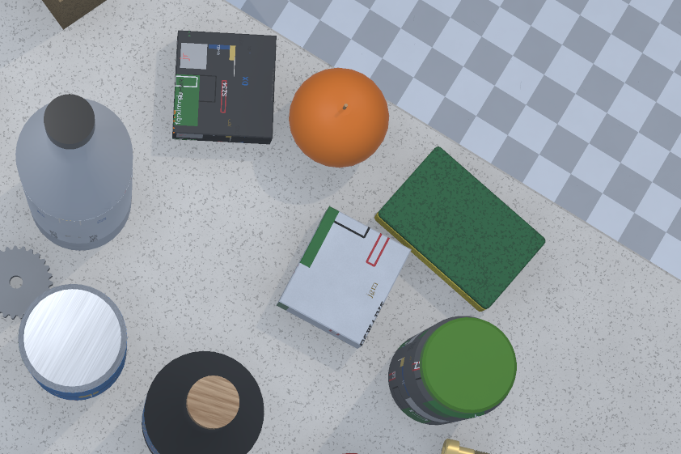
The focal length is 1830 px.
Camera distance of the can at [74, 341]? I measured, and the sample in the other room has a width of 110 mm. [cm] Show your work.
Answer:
Actual span: about 7.3 cm
Edges: (19, 342), (126, 342)
Span in the image = 126 - 19 = 107 px
Distance = focal length * actual span / span in the image = 1830 * 7.3 / 107 = 124.9 cm
